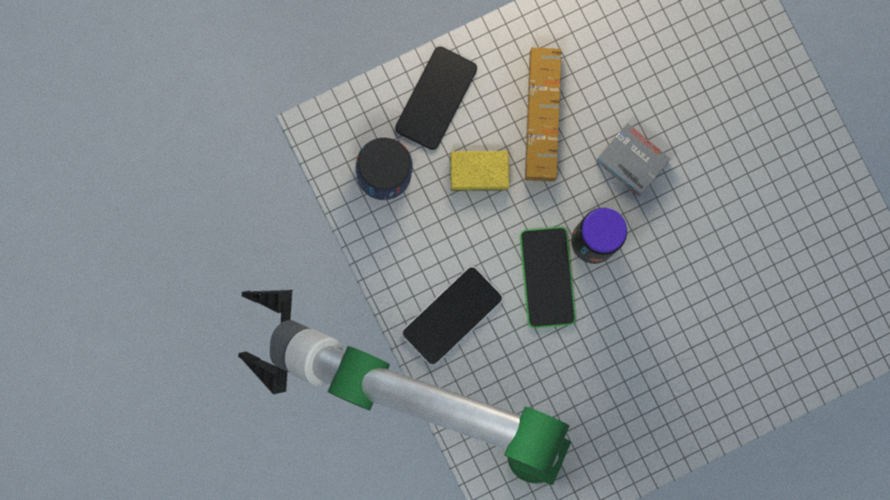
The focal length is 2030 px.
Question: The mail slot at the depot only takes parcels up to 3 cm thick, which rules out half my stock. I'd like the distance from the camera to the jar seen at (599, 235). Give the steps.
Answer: Real size ≈ 6.7 cm
Edge pixels: (582, 219), (615, 252)
Size in pixels = sqrt((615 - 582)^2 + (252 - 219)^2) = 47 px
Distance from the camera = focal length * real size / size in pixels = 2030 * 6.7 / 47 = 289.4 cm
